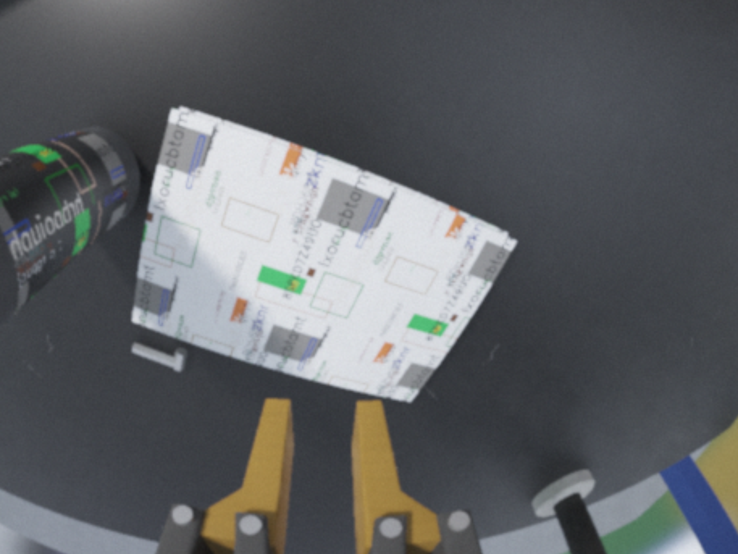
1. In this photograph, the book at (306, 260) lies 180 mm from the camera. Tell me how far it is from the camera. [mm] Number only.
180
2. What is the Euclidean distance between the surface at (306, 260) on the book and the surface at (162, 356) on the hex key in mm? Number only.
121
